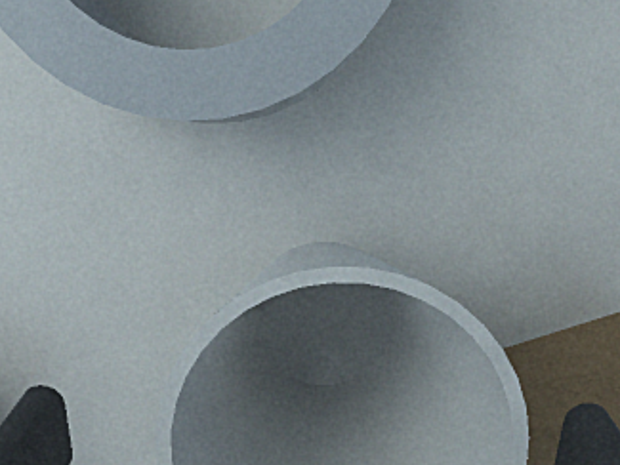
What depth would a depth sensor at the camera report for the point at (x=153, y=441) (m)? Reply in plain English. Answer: Seen from the camera, the point at (x=153, y=441) lies at a depth of 0.208 m.
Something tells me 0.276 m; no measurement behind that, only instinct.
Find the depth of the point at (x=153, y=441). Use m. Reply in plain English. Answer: The depth of the point at (x=153, y=441) is 0.208 m.
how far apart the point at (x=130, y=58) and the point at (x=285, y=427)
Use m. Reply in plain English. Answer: The distance from the point at (x=130, y=58) to the point at (x=285, y=427) is 0.107 m.
